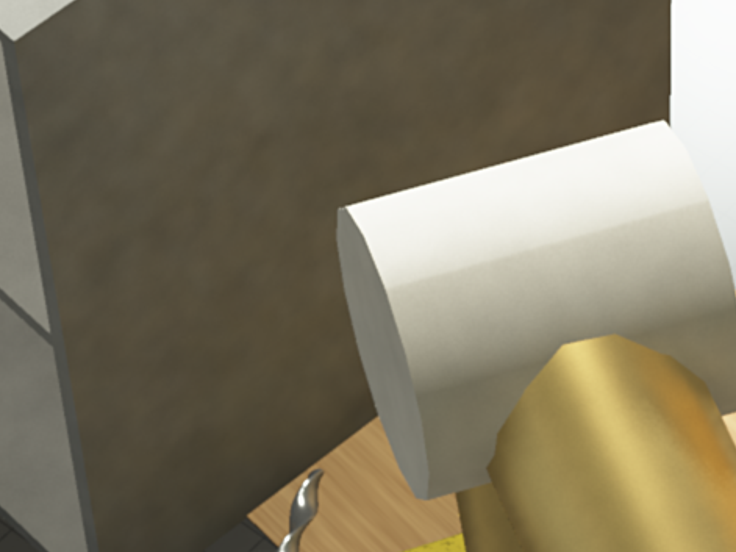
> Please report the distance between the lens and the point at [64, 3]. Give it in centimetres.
161 cm.
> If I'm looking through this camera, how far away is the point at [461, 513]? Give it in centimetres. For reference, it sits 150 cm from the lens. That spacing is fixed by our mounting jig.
150 cm.
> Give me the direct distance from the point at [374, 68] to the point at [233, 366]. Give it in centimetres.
14 cm.
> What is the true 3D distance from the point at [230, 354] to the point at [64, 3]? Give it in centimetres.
25 cm.
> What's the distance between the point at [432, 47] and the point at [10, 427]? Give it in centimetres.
27 cm.
